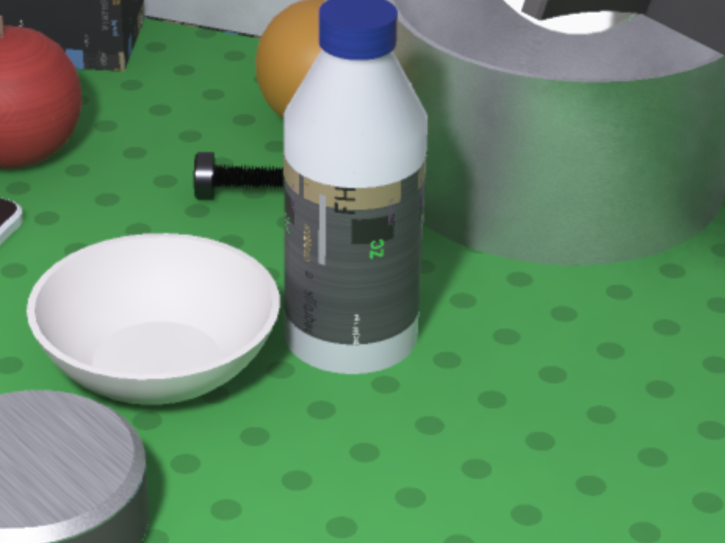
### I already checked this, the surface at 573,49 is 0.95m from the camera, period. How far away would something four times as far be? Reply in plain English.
It works out to 3.8m.

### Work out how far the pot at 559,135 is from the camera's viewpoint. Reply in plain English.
Relative to the camera, the pot at 559,135 sits at a depth of 0.792m.

